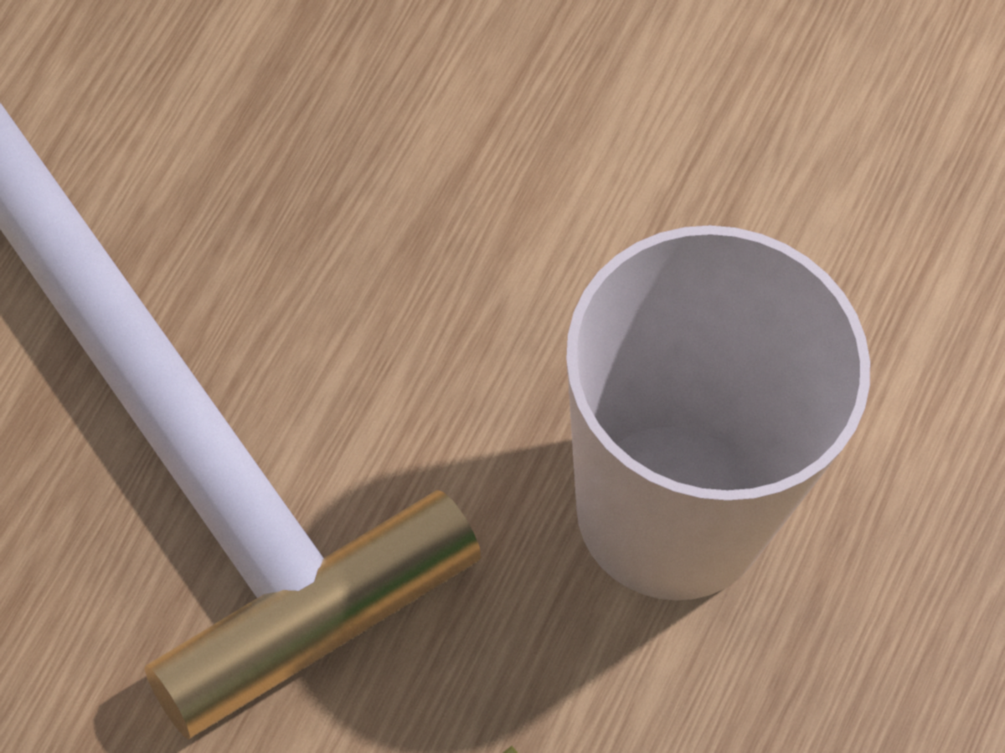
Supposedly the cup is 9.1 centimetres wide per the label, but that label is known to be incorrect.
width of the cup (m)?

0.088 meters

